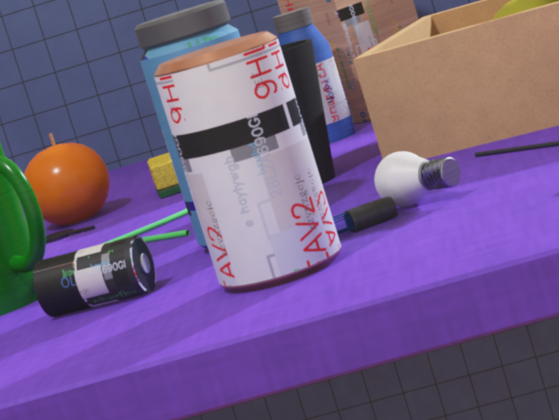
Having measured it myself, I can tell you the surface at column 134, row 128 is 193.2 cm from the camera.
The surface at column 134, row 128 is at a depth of 193.2 cm.
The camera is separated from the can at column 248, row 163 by 100.4 cm.
